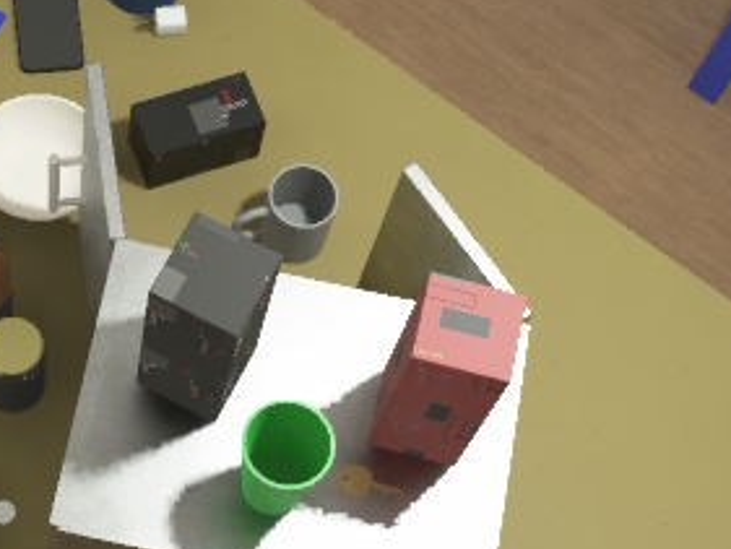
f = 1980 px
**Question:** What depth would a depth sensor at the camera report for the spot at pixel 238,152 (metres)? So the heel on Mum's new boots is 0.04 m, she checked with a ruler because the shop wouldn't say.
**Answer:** 2.03

